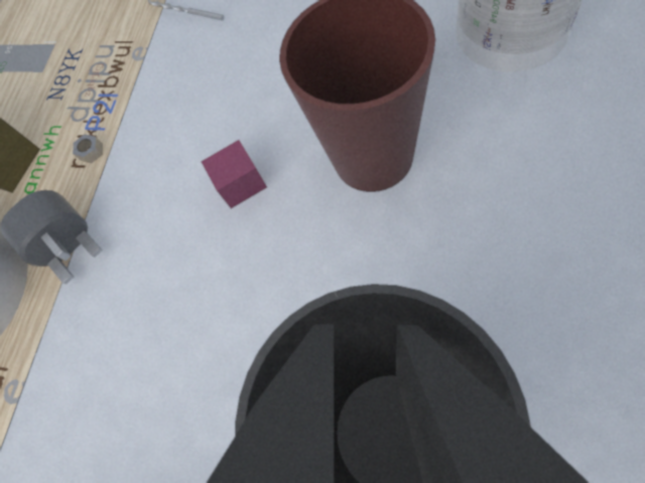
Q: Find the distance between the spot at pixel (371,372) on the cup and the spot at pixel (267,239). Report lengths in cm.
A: 9.9 cm
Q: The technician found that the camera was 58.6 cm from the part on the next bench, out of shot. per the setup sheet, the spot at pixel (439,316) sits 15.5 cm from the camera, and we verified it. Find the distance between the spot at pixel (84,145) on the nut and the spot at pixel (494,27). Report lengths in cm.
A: 26.6 cm
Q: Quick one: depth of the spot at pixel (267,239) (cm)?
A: 28.6 cm
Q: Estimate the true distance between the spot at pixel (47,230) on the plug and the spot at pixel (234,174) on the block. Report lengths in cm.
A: 11 cm
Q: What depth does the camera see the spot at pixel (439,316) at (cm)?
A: 15.5 cm
